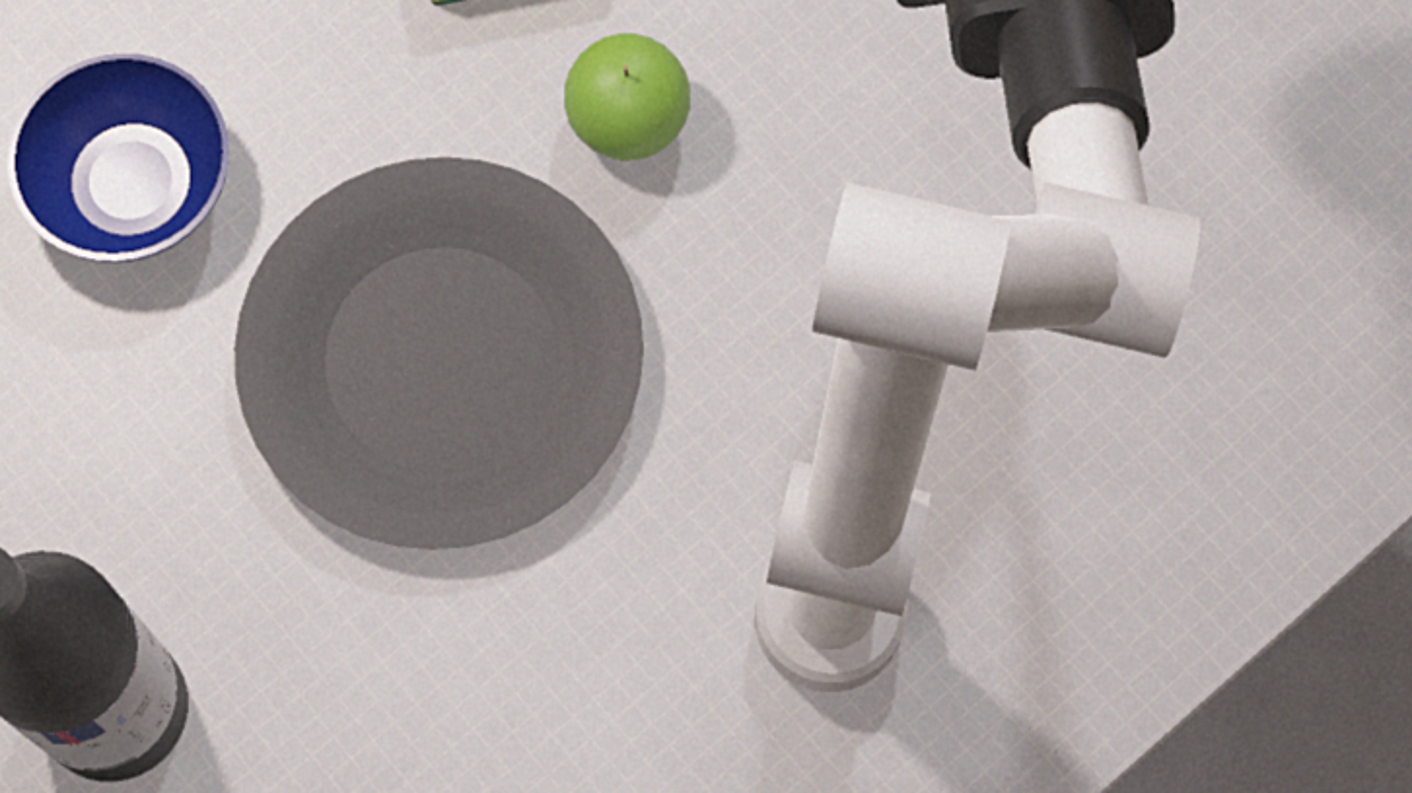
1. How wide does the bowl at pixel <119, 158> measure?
0.11 metres
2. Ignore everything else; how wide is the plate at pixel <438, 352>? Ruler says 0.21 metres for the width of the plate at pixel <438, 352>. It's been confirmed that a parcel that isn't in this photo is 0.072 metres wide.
0.21 metres
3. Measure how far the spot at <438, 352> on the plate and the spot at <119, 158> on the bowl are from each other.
0.2 metres
